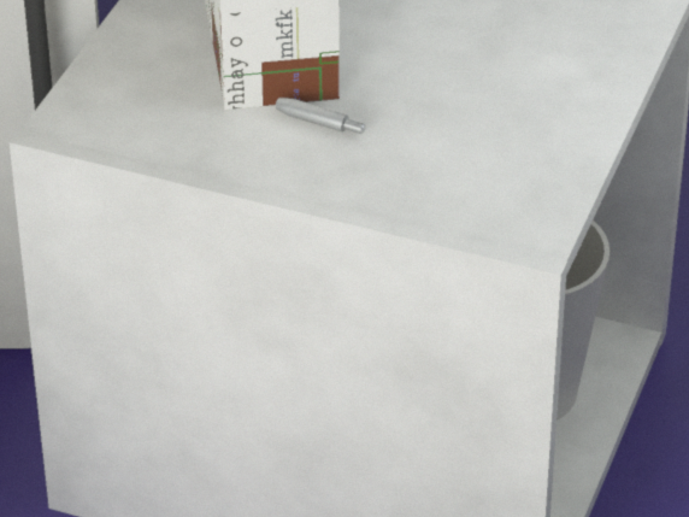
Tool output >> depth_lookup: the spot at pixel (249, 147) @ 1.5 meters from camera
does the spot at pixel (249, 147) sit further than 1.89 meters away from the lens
no
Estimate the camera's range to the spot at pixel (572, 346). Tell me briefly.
That's 1.69 meters.
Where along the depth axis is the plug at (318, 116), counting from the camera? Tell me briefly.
The camera is 1.51 meters from the plug at (318, 116).
